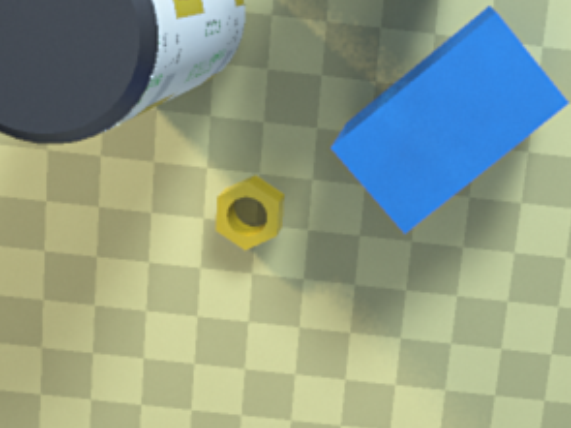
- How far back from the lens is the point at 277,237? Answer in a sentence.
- It's 402 millimetres away.
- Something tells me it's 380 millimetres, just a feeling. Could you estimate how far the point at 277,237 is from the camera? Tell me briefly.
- Depth: 402 millimetres.
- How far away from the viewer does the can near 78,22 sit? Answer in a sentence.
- The can near 78,22 sits about 265 millimetres away.
